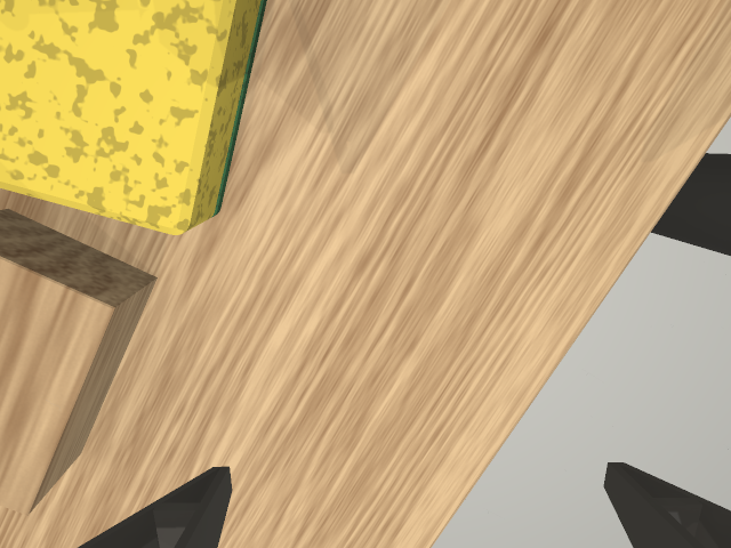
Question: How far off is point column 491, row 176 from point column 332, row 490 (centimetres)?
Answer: 11.5

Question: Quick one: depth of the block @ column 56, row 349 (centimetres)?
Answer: 12.2

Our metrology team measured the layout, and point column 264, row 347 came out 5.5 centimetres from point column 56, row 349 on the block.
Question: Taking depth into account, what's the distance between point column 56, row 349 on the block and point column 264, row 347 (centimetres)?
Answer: 5.5

